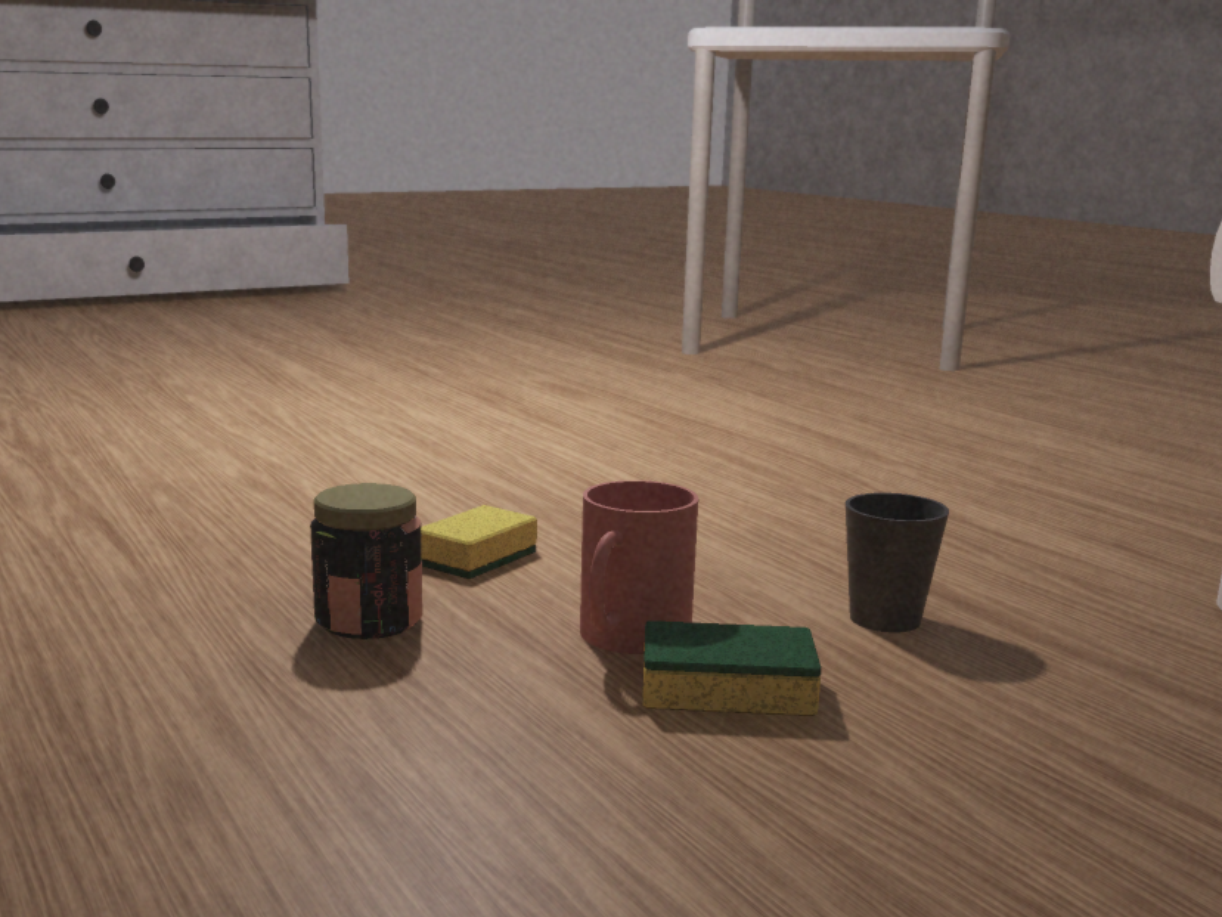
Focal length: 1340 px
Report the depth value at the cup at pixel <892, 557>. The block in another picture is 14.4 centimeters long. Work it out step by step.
Real size ≈ 10.6 cm
Edge pixels: (897, 493), (897, 631)
Apparent size = 631 − 493 = 138 px
Depth = focal length × real size ÷ apparent size = 1340 × 10.6 ÷ 138 = 102.9 cm
